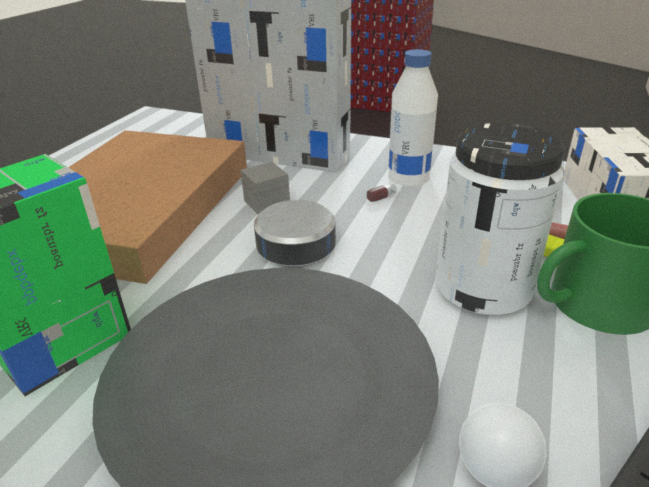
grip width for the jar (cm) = 8.5
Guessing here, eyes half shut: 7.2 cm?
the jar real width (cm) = 8.5
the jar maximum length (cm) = 16.4
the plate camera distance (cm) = 40.2
